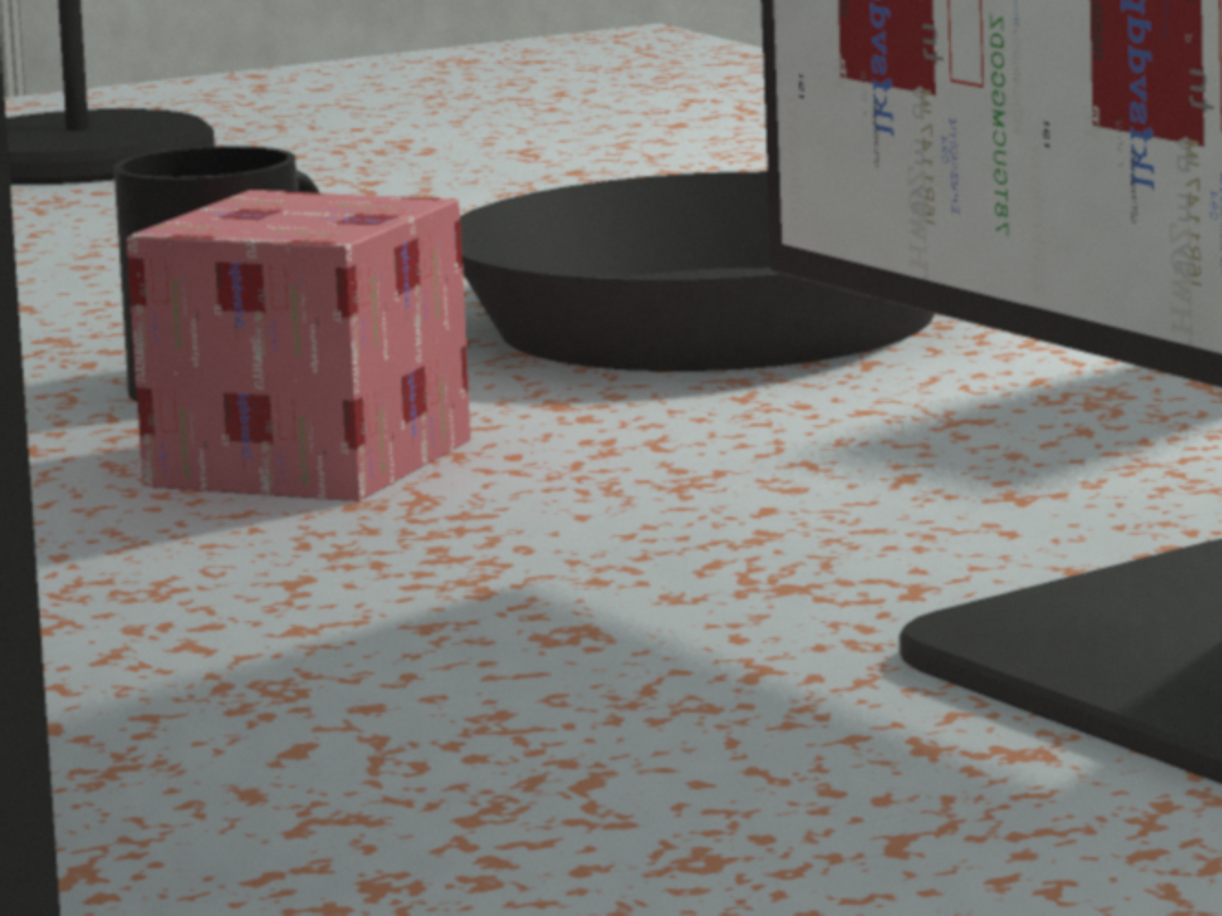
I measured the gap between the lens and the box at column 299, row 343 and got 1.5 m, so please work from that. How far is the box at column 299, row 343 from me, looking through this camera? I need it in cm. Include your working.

Depth = 150.0 cm (as stated)
No estimate is needed, so the answer is 150.0 cm.
